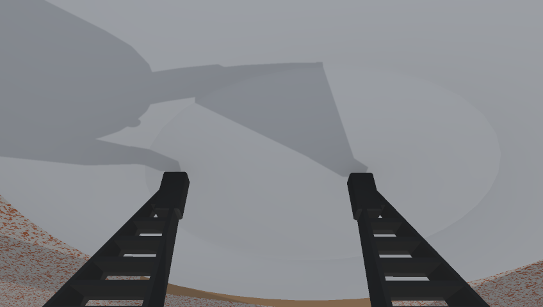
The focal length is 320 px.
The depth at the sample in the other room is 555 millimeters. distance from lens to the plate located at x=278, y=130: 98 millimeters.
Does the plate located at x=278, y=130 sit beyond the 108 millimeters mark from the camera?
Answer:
No.
